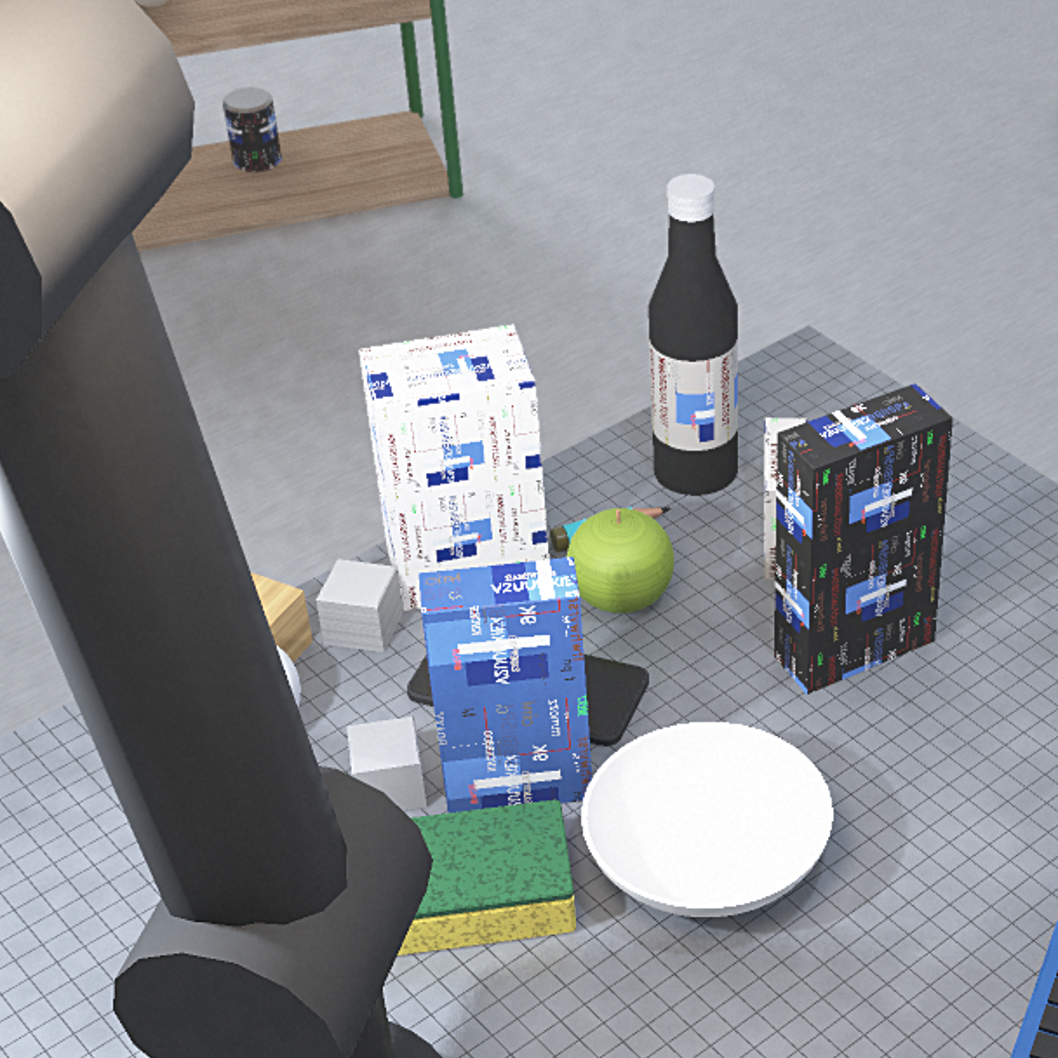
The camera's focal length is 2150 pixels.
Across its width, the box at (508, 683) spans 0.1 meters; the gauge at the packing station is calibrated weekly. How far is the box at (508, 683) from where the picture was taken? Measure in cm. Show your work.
Real size = 10.0 cm (given)
Edges: (431, 694), (584, 678)
Size in the image = √((584 - 431)² + (694 - 678)²) = 154 px
Depth = focal length · real size / size in the image = 2150 · 10.0 / 154 = 139.6 cm
